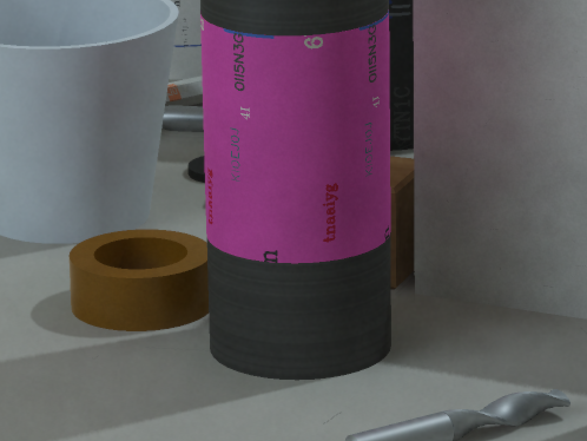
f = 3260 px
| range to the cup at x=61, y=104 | 114.8 cm |
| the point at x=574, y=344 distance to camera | 107.4 cm |
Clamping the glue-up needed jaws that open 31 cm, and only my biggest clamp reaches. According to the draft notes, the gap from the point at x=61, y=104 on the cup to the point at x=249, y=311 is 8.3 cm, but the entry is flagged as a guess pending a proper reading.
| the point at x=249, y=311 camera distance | 104.6 cm |
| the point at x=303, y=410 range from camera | 102.5 cm |
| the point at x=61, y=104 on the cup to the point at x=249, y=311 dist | 14.1 cm |
